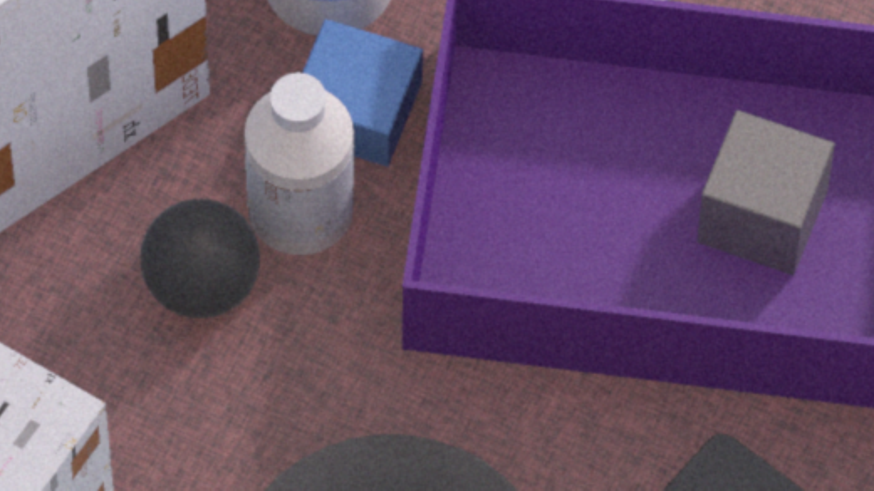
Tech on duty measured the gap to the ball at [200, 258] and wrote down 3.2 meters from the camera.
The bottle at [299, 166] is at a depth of 3.2 meters.
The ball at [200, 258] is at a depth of 3.2 meters.
